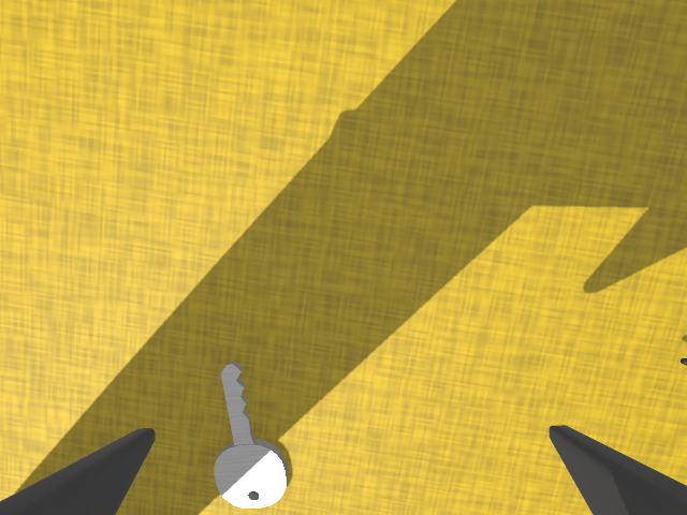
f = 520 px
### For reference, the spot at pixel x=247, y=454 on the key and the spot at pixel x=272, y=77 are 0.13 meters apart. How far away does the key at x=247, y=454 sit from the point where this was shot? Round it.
0.19 meters

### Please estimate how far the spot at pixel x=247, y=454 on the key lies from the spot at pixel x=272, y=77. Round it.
0.13 meters

